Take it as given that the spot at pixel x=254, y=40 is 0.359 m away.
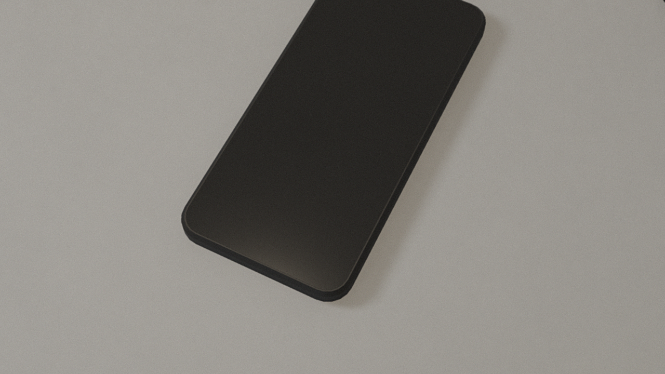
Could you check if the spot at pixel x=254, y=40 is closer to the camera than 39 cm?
Yes.
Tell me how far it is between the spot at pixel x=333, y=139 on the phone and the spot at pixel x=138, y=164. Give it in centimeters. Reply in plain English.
6.9 cm
